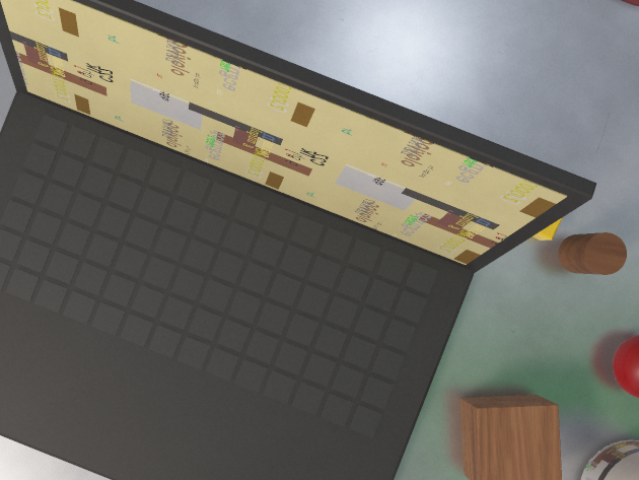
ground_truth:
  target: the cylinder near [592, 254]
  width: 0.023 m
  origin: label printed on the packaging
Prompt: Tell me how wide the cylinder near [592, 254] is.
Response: 0.023 m

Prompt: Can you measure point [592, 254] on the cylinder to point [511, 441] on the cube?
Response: 0.119 m

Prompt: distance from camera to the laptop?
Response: 0.692 m

